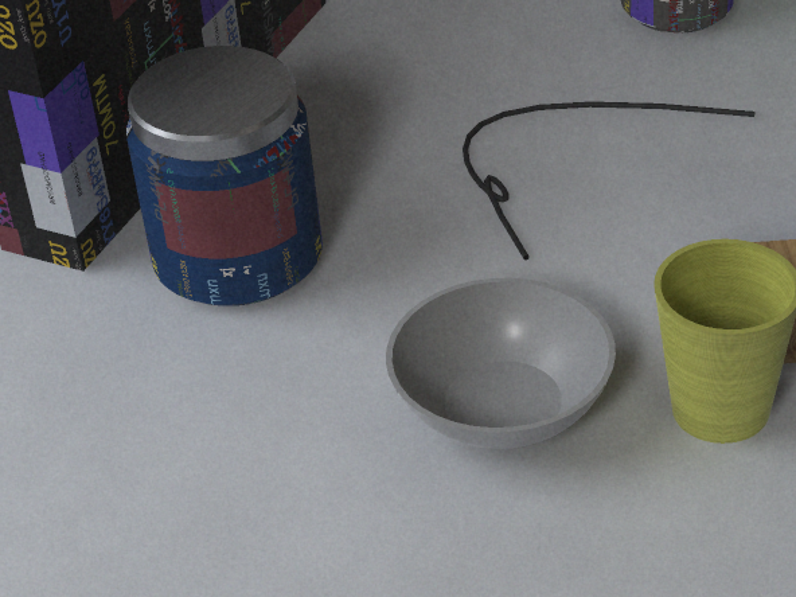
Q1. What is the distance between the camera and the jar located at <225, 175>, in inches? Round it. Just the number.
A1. 36

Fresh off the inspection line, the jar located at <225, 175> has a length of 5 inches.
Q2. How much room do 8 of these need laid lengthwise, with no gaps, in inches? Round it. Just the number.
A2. 40

